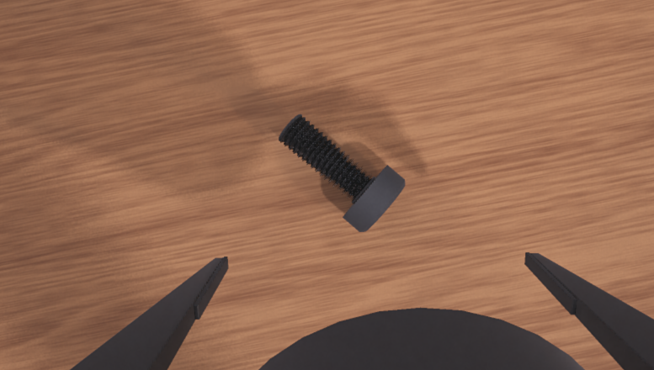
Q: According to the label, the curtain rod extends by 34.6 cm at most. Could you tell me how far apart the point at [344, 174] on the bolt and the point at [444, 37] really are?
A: ~8.5 cm
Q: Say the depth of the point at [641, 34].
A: ~22.2 cm
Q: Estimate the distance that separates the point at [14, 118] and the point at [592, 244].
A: ~27.9 cm
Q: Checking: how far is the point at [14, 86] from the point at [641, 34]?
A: ~30.1 cm
